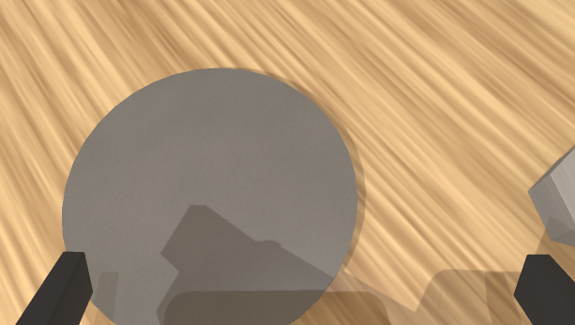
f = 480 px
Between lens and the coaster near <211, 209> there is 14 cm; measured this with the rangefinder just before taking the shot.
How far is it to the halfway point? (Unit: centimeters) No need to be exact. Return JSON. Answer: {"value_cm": 7}
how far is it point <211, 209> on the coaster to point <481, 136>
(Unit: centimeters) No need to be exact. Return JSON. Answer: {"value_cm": 9}
